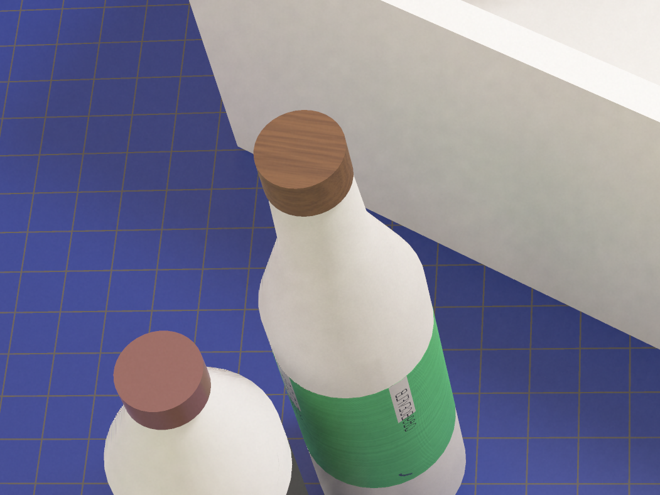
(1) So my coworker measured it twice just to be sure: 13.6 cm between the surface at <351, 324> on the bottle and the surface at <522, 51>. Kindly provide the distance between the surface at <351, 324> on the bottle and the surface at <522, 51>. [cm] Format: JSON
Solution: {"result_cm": 13.6}
